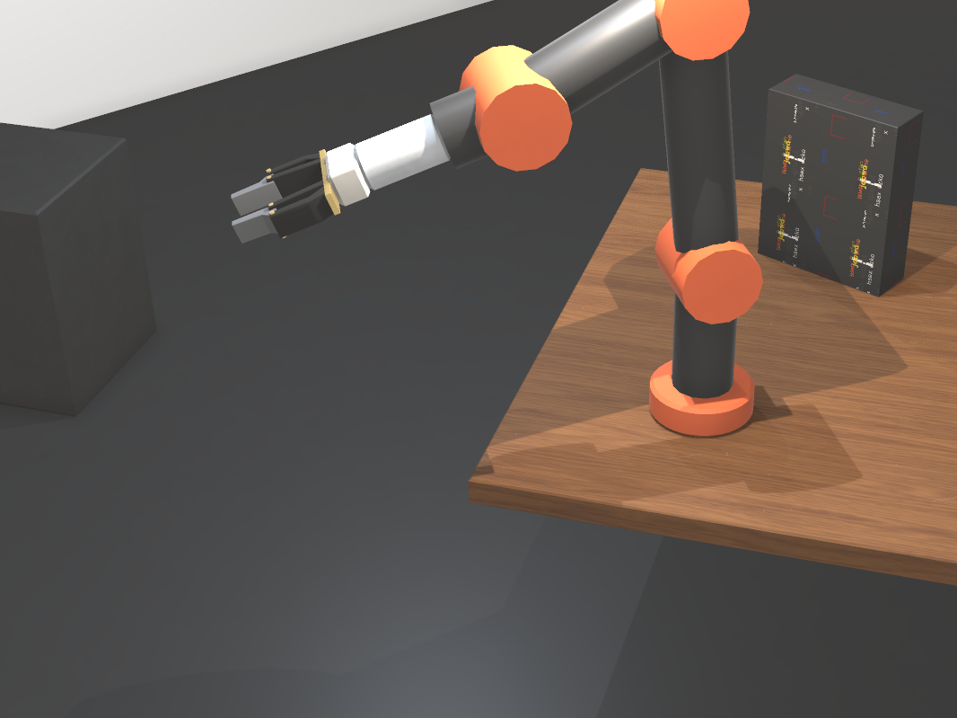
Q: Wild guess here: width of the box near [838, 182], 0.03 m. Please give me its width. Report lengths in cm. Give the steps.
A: Depth ~ 197.6 cm
Edges: (763, 176), (913, 194)
Span in pixels = sqrt((913 - 763)**2 + (194 - 176)**2) = 151 px
Focal length ~ 1670 px
True span = depth * span in pixels / focal length = 197.6 * 151 / 1670 = 17.9 cm
